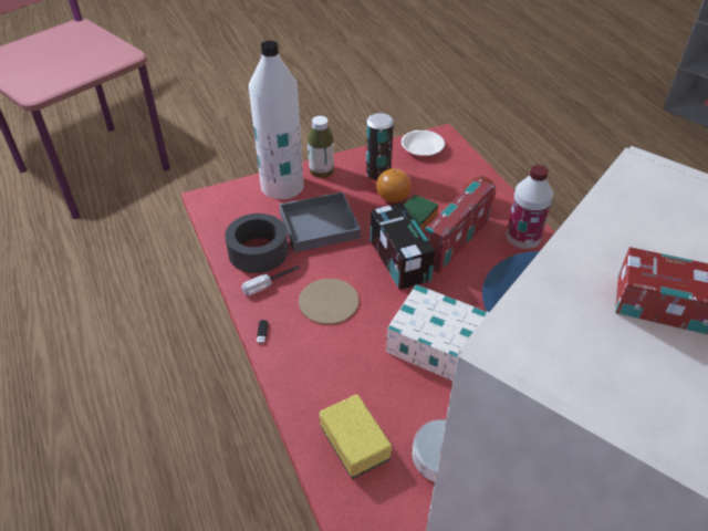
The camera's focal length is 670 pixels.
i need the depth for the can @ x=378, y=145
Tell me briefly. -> 133.5 centimetres or so.
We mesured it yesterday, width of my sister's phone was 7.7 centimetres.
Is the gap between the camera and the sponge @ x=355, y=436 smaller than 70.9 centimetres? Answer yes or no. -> no
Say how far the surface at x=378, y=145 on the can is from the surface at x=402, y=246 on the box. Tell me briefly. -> About 27.7 centimetres apart.
